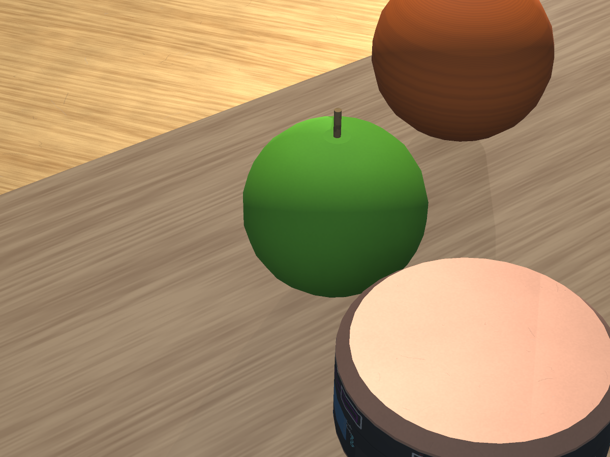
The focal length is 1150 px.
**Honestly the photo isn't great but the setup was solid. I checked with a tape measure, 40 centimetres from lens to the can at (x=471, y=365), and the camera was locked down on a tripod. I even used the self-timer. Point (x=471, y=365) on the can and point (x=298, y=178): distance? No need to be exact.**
10 centimetres

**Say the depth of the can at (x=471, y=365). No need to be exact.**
40 centimetres

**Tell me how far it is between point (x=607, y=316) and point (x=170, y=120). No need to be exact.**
91 centimetres

